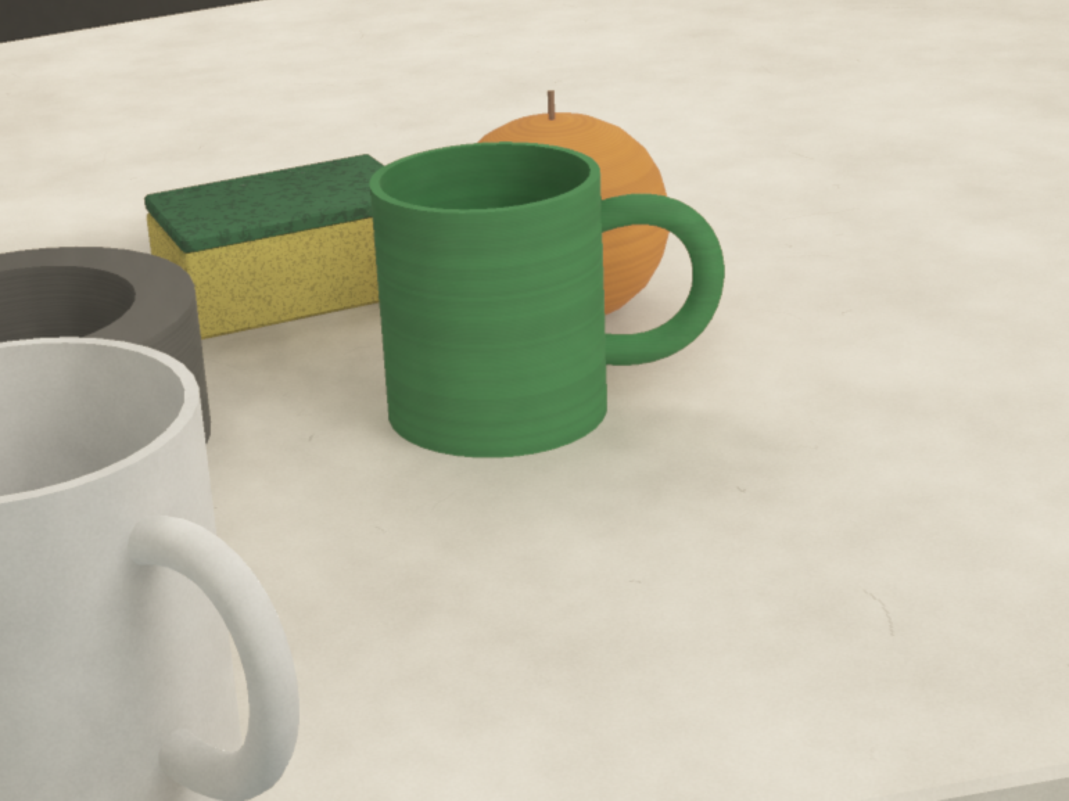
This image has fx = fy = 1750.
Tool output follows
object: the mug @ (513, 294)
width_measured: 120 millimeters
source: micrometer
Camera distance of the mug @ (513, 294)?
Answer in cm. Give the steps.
Physical span ≈ 12.0 cm (given)
Edges: (381, 309), (722, 281)
Apparent span = √((722 − 381)² + (309 − 281)²) = 342 px
Depth = focal length × physical span ÷ apparent span = 1750 × 12.0 ÷ 342 = 61.4 cm
